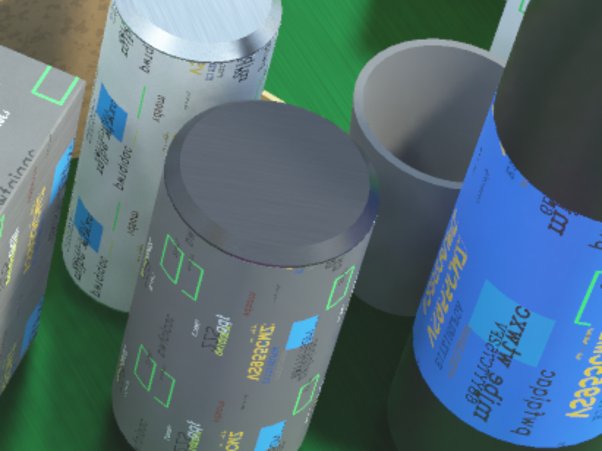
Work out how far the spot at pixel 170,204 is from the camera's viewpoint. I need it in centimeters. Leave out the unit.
82
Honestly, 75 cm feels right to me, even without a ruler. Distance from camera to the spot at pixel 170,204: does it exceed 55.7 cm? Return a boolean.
True
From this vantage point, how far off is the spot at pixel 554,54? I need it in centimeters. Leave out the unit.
78.1
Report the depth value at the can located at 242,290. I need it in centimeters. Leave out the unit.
81.9
